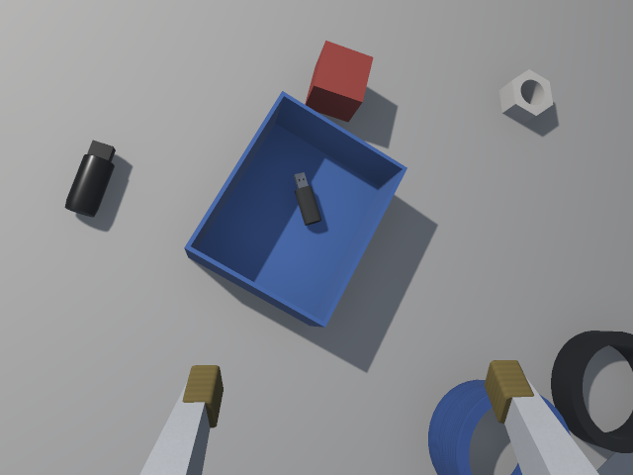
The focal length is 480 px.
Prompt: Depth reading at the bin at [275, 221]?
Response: Around 0.378 m

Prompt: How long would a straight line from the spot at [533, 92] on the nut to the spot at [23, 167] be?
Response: Around 0.434 m

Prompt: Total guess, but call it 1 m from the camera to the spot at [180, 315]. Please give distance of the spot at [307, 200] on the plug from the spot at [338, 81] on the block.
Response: Around 0.094 m

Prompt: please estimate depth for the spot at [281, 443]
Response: Around 0.355 m

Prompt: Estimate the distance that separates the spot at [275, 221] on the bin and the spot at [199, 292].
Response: Around 0.08 m

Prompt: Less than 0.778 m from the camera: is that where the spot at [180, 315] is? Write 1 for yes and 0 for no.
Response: 1

